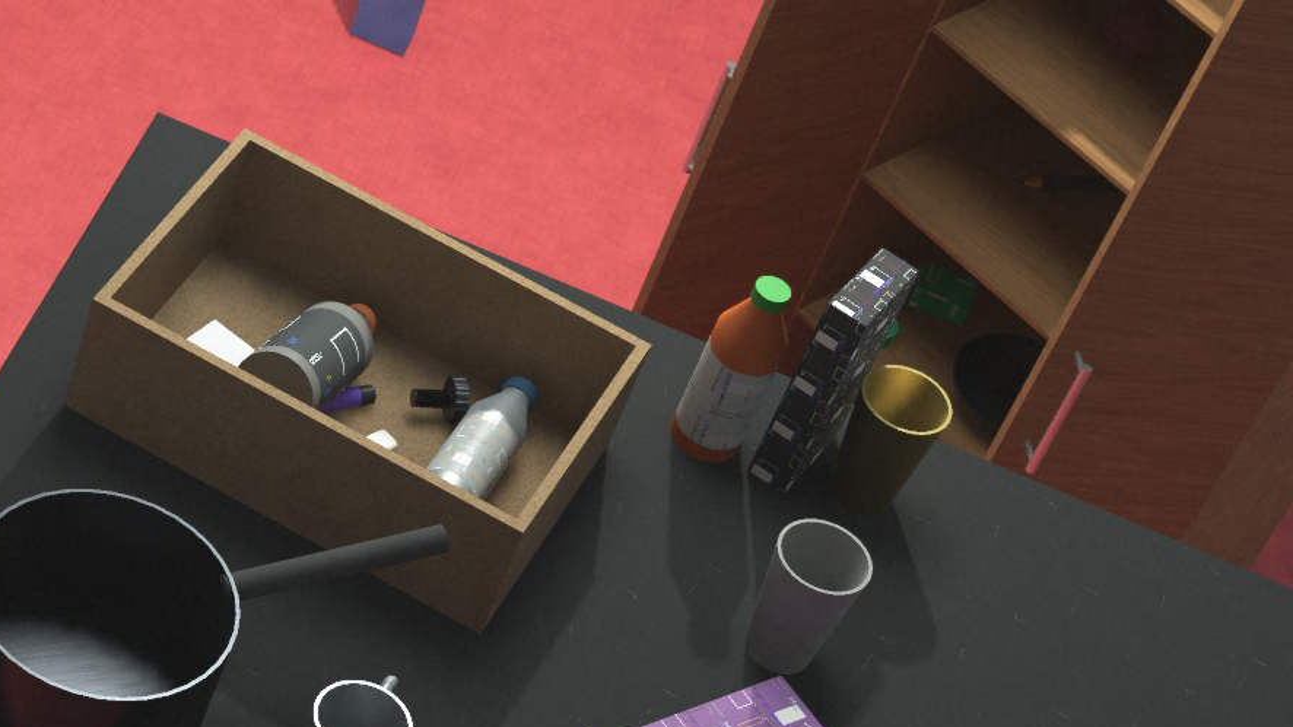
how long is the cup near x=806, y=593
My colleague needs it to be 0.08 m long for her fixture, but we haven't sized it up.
0.12 m
